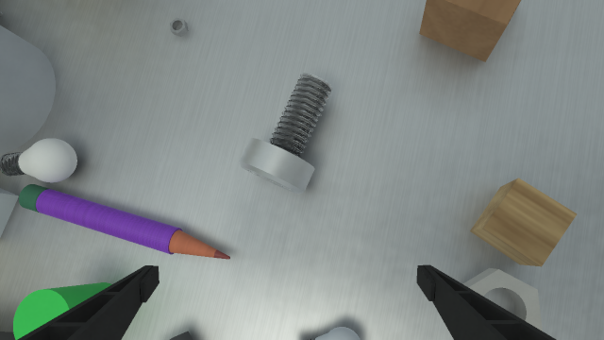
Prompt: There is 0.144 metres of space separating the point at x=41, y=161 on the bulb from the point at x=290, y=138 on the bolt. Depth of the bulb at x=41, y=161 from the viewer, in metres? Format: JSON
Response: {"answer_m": 0.24}

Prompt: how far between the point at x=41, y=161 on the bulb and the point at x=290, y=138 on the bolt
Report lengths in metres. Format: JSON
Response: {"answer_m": 0.144}

